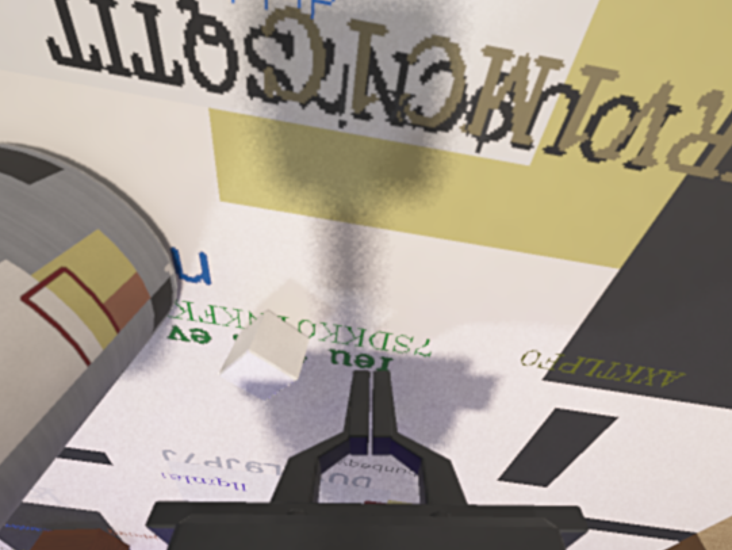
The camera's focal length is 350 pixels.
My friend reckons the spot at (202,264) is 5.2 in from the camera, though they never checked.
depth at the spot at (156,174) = 4.1 in
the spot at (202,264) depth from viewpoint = 4.8 in
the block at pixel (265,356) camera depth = 4.7 in
